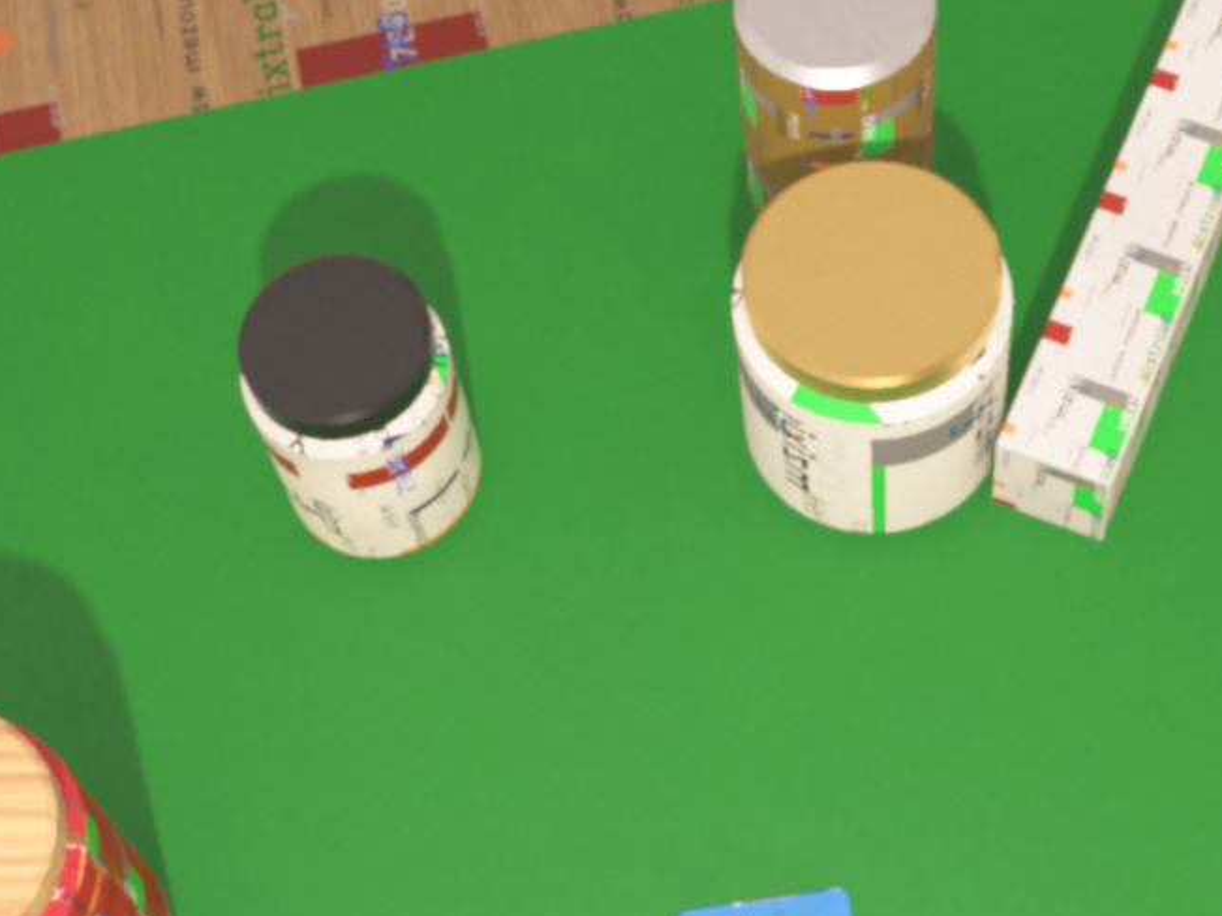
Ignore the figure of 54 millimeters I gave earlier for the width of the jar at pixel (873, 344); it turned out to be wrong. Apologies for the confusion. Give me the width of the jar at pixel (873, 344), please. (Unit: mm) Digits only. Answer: 85
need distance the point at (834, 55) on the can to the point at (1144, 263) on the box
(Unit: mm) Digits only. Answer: 133
